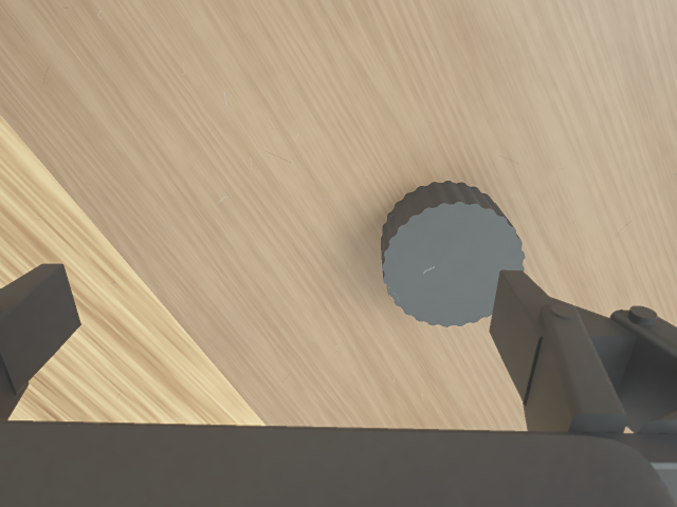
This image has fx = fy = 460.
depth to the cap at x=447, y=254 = 0.18 m
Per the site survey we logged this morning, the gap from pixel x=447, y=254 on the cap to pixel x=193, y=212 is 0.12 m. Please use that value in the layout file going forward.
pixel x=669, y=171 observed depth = 0.2 m
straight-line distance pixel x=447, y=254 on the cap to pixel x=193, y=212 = 0.12 m
